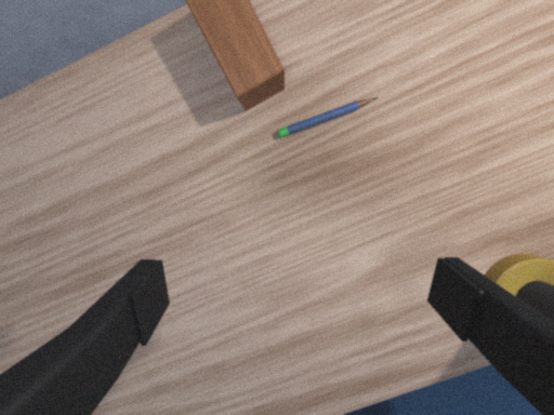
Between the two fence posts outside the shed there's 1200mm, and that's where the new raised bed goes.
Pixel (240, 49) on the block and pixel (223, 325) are 303mm apart.
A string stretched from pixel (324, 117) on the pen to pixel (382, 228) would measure 142mm.
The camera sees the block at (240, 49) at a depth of 212mm.
